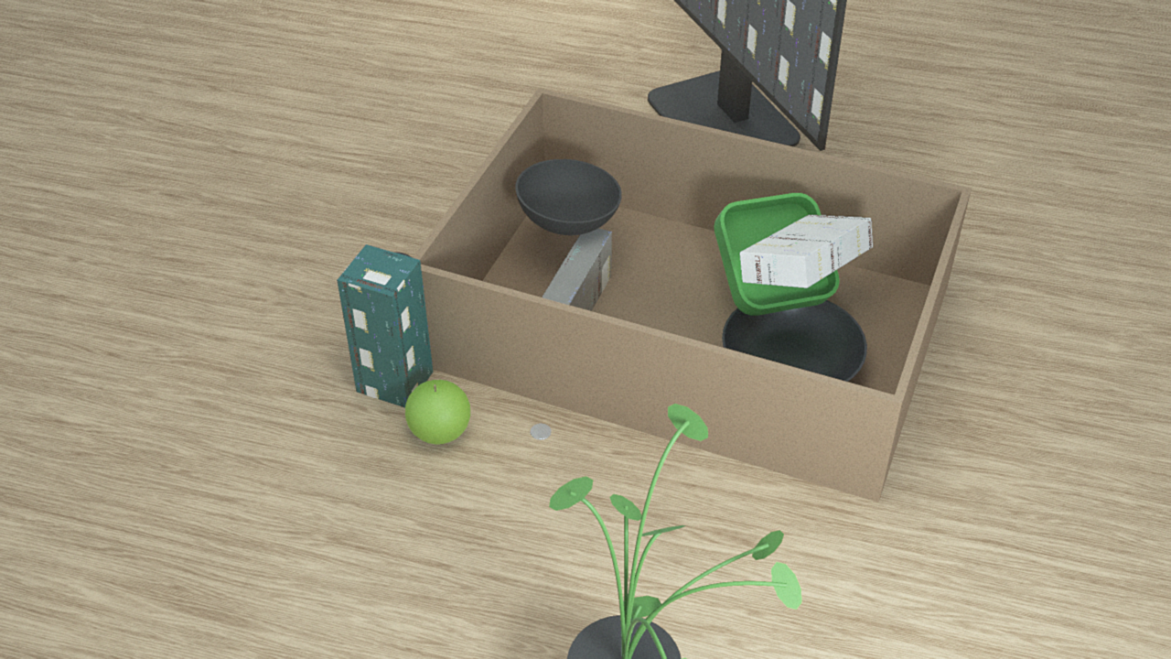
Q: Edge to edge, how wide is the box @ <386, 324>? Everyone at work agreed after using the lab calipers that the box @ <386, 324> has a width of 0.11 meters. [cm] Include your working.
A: Actual size: about 11.0 cm (your figure)
No estimate is needed, so the answer is 11.0 cm.
